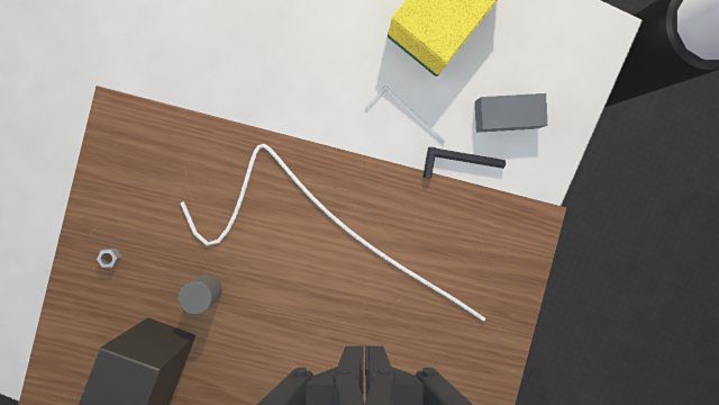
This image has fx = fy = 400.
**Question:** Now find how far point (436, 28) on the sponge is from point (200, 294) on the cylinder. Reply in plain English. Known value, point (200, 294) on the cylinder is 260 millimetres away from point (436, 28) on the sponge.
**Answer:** Taking depth into account, point (200, 294) on the cylinder and point (436, 28) on the sponge are 260 millimetres apart.

